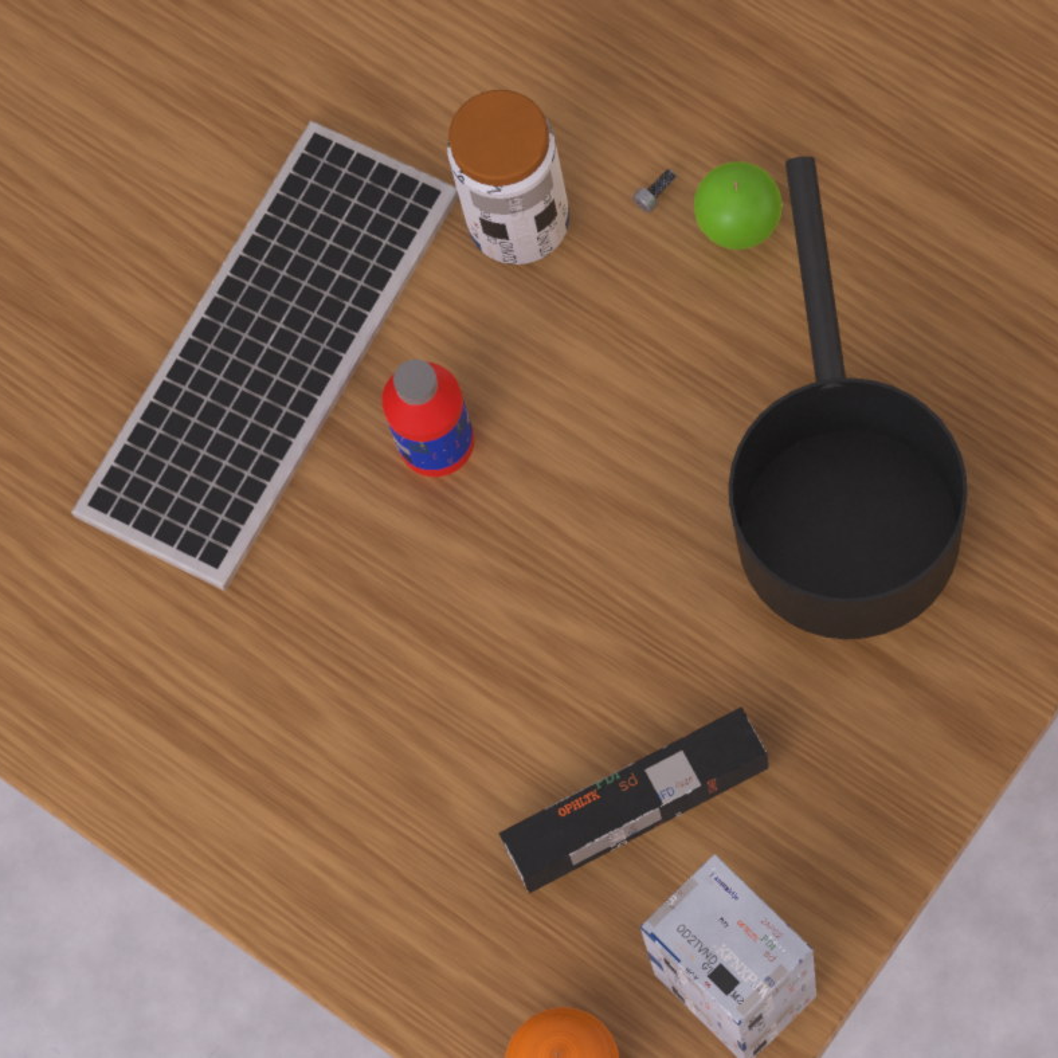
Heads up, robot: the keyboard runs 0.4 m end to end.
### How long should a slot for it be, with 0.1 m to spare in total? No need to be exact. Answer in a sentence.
Going by the figure you gave, it's 0.5 m.

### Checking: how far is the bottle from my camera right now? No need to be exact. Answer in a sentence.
That's 2.7 m.

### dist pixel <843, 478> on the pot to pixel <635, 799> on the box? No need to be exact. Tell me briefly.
Straight line: 0.3 m.

